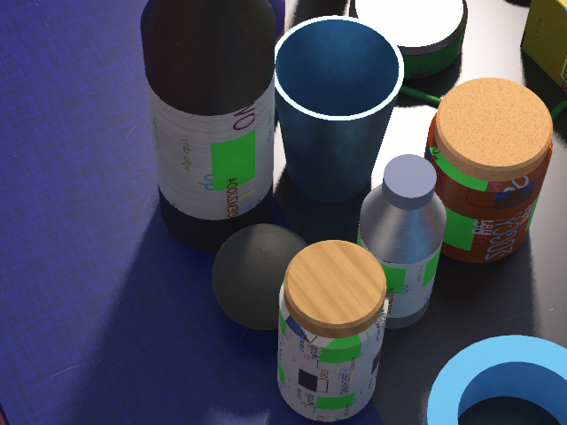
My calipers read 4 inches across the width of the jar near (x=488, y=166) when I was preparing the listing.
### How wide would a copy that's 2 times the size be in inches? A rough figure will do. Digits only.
8

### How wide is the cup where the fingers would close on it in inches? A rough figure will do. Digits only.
4

